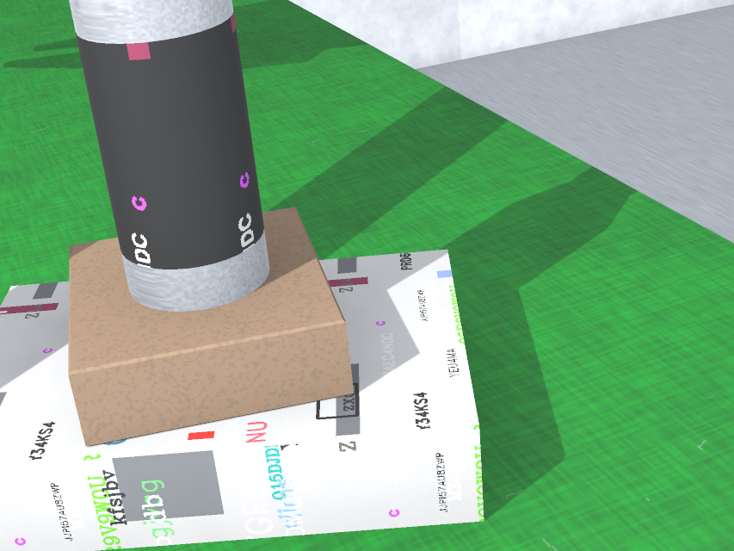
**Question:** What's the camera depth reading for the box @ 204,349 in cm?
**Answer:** Around 33.7 centimetres.

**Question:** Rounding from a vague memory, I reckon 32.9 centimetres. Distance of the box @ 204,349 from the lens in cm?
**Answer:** 33.7 centimetres.

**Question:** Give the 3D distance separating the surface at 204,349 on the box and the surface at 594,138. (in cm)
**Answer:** It's about 244.6 centimetres.

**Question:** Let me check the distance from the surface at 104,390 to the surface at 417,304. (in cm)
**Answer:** Approximately 11.9 centimetres.

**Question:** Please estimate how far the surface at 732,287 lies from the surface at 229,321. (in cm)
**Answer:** They're about 22.4 centimetres apart.

